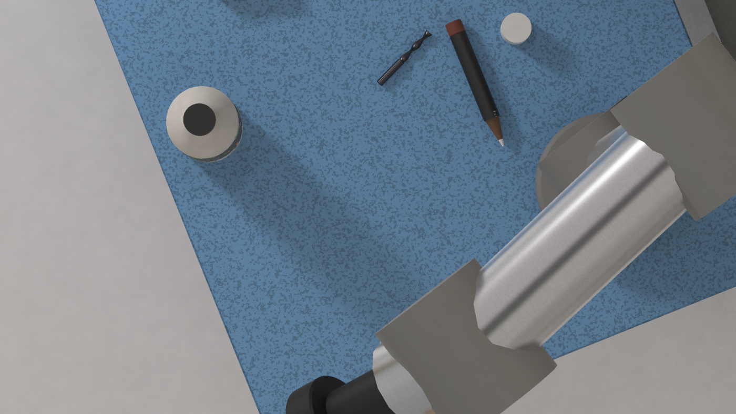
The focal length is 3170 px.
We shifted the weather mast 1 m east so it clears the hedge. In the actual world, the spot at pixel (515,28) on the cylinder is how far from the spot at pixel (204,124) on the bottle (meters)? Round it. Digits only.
0.3
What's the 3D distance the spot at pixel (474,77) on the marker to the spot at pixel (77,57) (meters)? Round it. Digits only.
1
